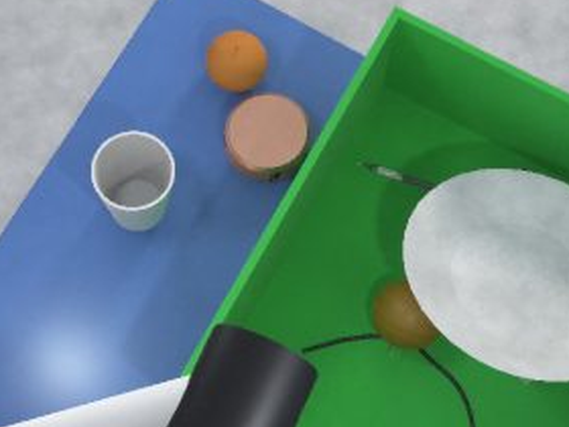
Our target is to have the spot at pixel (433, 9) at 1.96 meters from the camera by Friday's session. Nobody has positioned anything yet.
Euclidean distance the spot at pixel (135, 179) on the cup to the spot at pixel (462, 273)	0.35 meters.
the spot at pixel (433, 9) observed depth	2.65 meters.
